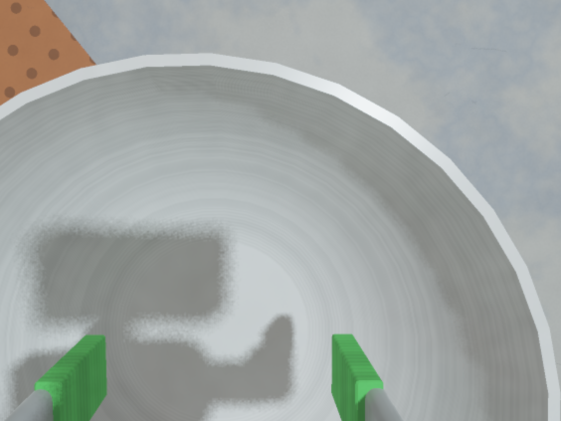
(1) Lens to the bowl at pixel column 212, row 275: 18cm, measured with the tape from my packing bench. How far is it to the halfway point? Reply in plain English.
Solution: It works out to 9cm.
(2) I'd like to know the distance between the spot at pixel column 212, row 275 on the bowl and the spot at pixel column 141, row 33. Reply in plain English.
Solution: Going straight from the spot at pixel column 212, row 275 on the bowl to the spot at pixel column 141, row 33 covers 11.2cm.
